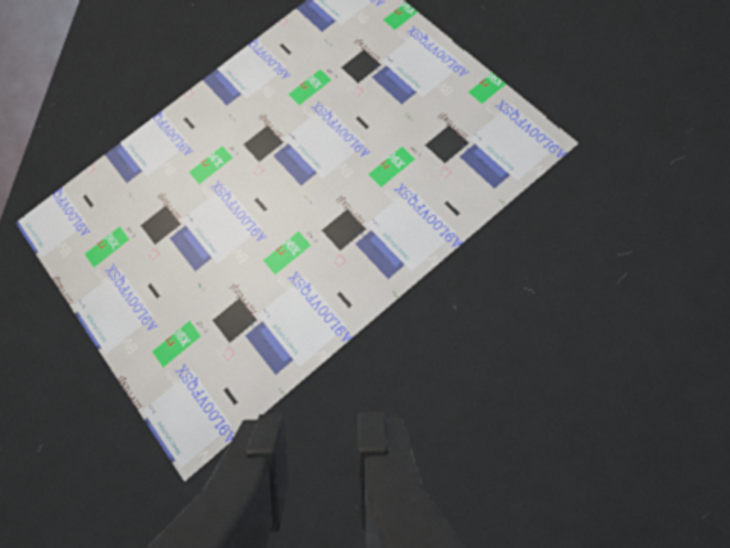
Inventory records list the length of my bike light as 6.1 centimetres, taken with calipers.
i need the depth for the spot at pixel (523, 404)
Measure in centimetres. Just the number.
30.3
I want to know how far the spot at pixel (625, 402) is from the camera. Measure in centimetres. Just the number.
29.7
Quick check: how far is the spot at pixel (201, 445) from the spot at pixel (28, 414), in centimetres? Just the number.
11
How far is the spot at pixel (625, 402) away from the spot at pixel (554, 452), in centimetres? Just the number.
4.5
